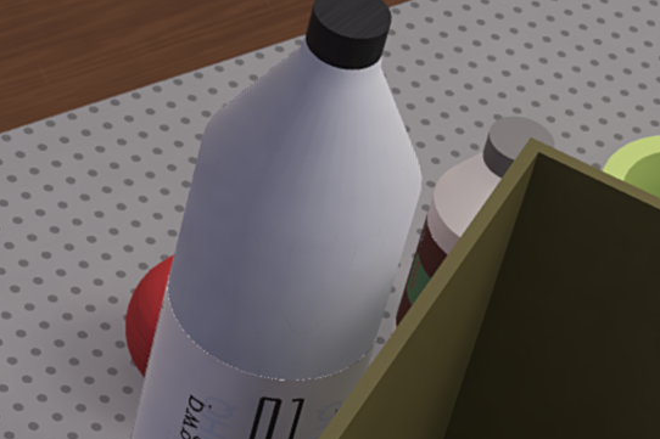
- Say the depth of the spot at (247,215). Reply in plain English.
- Its depth is about 1.28 meters.
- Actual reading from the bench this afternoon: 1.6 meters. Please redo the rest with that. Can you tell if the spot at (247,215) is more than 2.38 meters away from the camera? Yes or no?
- No.
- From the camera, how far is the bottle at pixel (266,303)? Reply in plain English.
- The depth is 1.63 meters.
